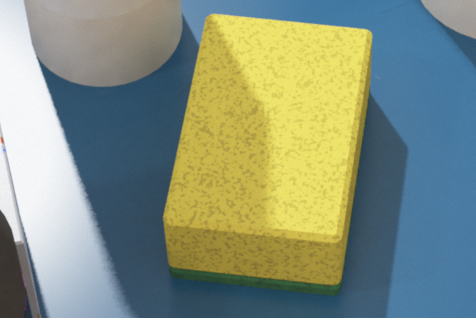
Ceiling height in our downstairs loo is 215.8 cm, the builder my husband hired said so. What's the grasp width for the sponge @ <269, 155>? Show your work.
Distance: about 70.3 cm
Edges: (179, 140), (359, 167)
Apparent size = sqrt((359 - 179)^2 + (167 - 140)^2) = 182 px
Focal length: about 1960 px
Physical size = distance * apparent size / focal length = 70.3 * 182 / 1960 = 6.5 cm
